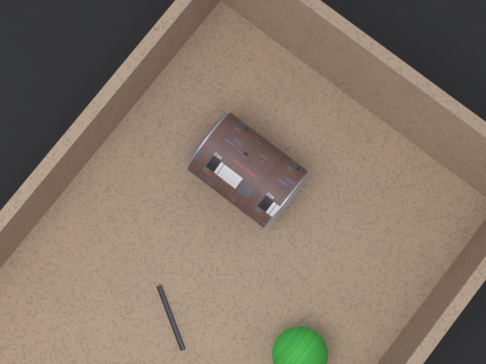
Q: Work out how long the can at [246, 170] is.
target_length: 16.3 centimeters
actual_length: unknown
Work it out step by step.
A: Depth ≈ 96.8 cm
Endpoints: (203, 136), (289, 202)
Span in the image = √((289 − 203)² + (202 − 136)²) = 108 px
Focal length ≈ 960 px
True span = depth × span in the image / focal length = 96.8 × 108 / 960 = 10.9 cm
